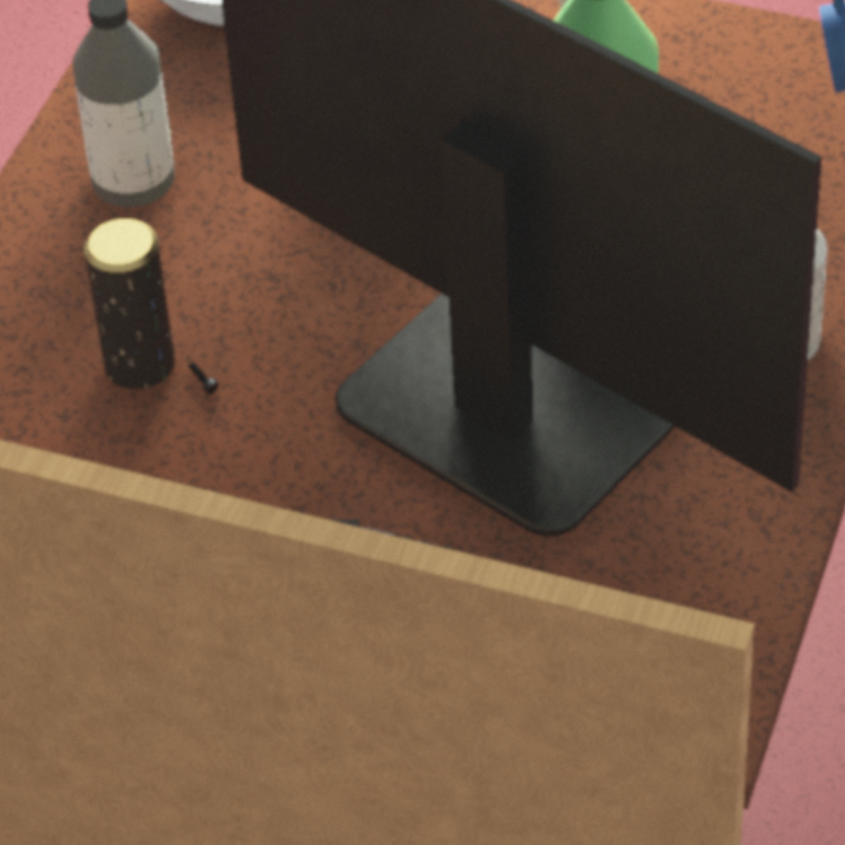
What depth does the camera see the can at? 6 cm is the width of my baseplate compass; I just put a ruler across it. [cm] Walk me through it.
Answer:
Actual size ~ 5.2 cm
Edge pixels: (94, 310), (165, 298)
Apparent size = sqrt((165 - 94)**2 + (310 - 298)**2) = 72 px
Focal length ~ 3020 px
Depth = focal length * actual size / apparent size = 3020 * 5.2 / 72 = 218.1 cm
